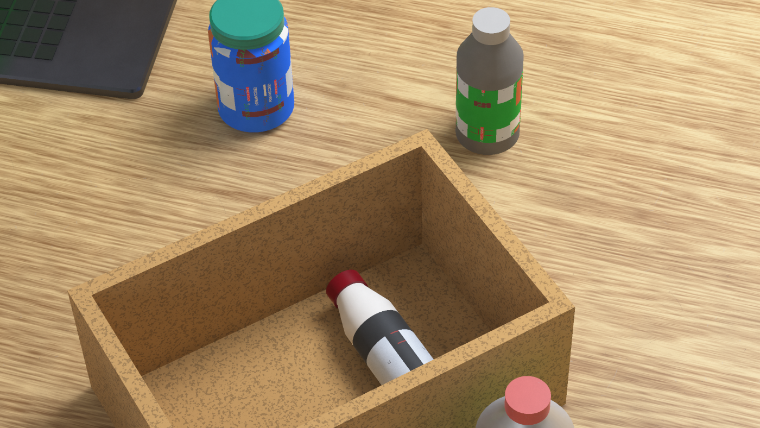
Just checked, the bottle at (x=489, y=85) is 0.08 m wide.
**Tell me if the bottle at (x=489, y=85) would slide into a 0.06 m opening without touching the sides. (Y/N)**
N

